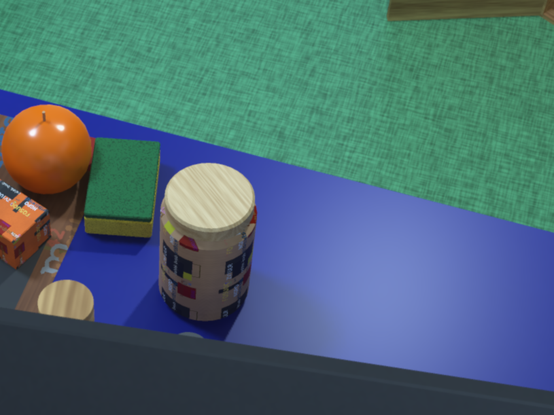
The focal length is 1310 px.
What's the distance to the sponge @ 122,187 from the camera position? approximately 111 cm
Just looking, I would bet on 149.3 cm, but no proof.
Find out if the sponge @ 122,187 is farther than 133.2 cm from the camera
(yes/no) no
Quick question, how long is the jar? approximately 13 cm
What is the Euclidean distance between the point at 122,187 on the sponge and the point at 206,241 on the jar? approximately 15.4 cm
